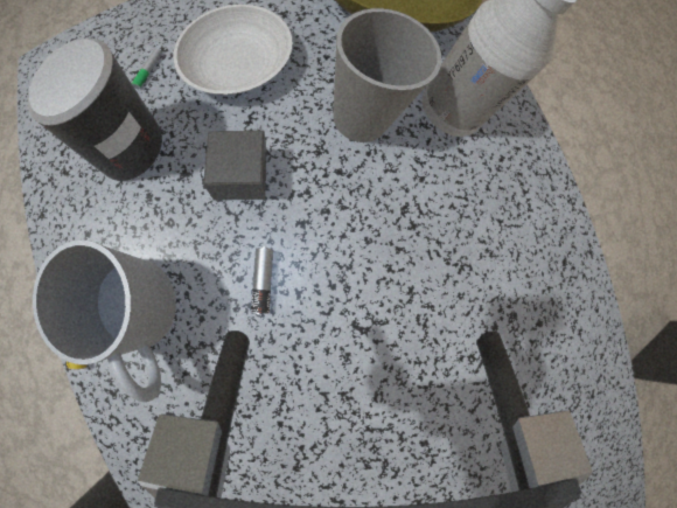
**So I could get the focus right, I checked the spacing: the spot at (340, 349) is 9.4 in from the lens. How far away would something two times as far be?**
18.8 in

